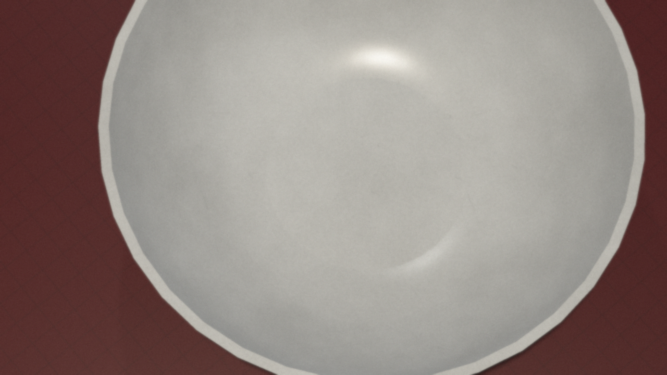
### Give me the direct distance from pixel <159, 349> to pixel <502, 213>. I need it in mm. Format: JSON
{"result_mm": 117}

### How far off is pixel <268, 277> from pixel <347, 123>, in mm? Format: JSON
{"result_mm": 59}

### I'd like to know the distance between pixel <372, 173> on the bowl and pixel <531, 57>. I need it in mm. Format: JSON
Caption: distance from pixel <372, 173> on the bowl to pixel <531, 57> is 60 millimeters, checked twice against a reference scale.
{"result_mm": 60}

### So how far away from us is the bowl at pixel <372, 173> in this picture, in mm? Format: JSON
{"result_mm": 515}

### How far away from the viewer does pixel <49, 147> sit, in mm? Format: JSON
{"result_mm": 521}

